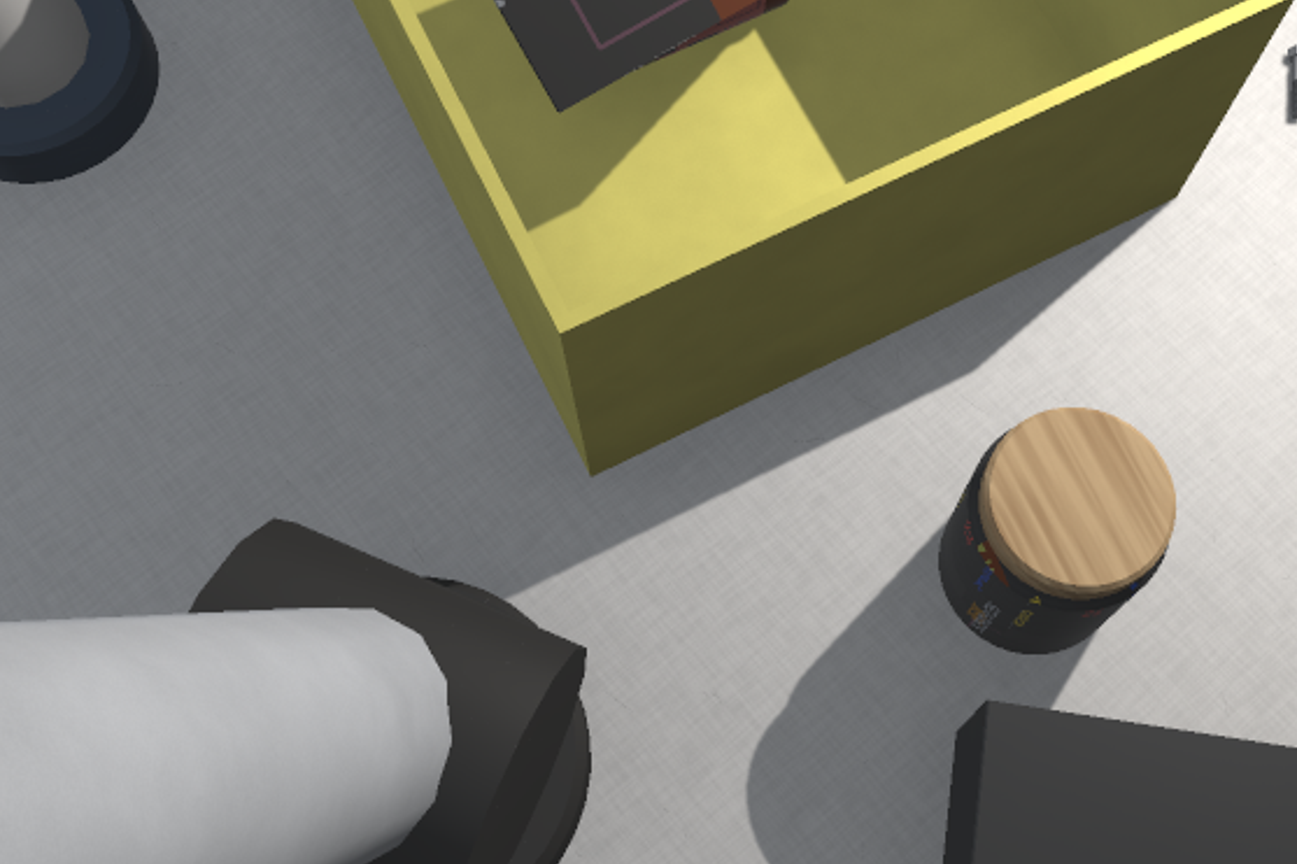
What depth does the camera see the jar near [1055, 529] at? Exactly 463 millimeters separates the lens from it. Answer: The camera sees the jar near [1055, 529] at a depth of 463 millimeters.
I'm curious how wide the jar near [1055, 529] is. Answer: The true width of the jar near [1055, 529] is 56 millimeters.
